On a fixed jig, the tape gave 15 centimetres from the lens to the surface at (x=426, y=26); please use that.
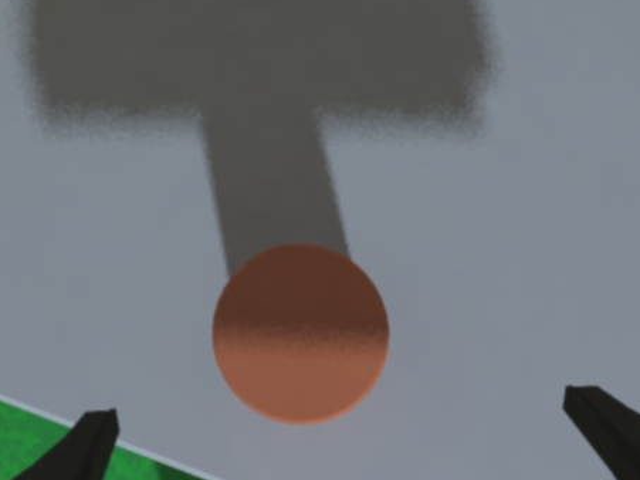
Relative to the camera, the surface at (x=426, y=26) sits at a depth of 15 centimetres.
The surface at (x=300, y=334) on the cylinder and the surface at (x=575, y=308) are 7.4 centimetres apart.
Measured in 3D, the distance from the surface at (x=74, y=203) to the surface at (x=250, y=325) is 7.3 centimetres.
